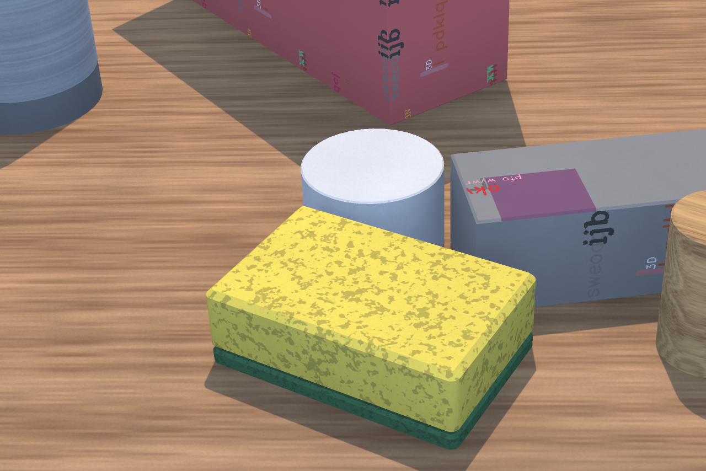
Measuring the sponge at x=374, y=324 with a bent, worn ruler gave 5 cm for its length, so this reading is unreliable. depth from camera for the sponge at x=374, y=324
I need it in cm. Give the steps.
Real size ≈ 9.2 cm
Edge pixels: (235, 266), (514, 370)
Size in pixels = √((514 − 235)² + (370 − 266)²) = 298 px
Focal length ≈ 1270 px
Depth = focal length × real size / size in pixels = 1270 × 9.2 / 298 = 39.2 cm
